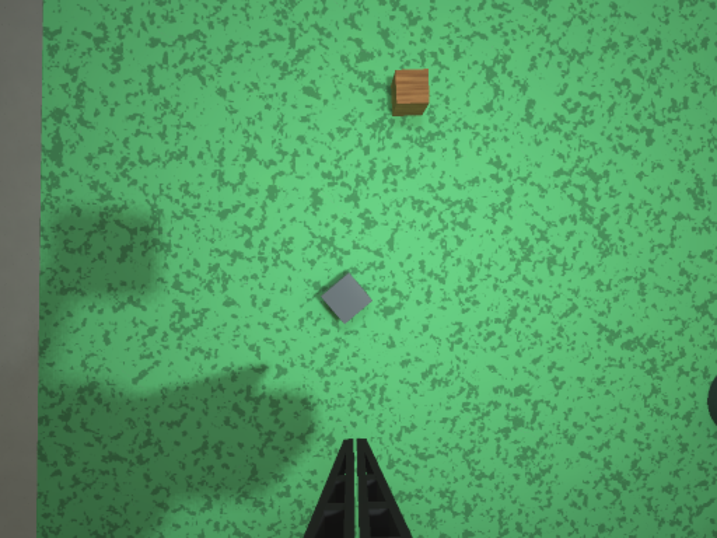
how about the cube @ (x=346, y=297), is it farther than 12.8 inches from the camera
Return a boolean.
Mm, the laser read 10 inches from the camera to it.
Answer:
False
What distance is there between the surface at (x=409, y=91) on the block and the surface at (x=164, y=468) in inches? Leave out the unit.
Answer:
13.4
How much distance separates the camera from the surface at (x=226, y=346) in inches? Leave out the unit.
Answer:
11
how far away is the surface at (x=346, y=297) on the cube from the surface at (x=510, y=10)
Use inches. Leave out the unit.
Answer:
10
